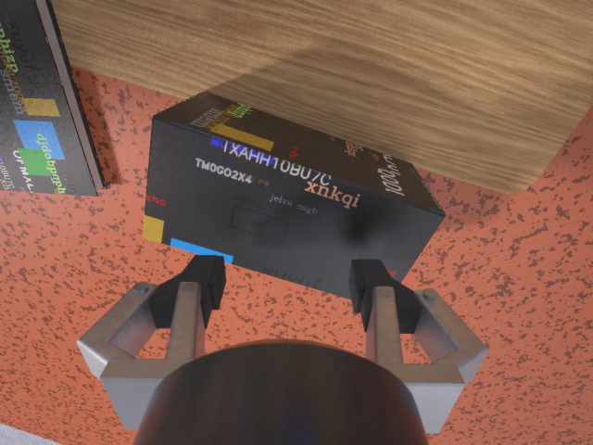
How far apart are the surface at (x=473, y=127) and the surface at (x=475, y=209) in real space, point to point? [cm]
5 centimetres
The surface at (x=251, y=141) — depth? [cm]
12.6 centimetres
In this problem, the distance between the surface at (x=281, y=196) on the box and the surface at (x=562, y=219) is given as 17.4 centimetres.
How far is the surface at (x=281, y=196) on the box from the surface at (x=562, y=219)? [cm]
17.4 centimetres
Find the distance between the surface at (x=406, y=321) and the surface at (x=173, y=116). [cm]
11.2 centimetres
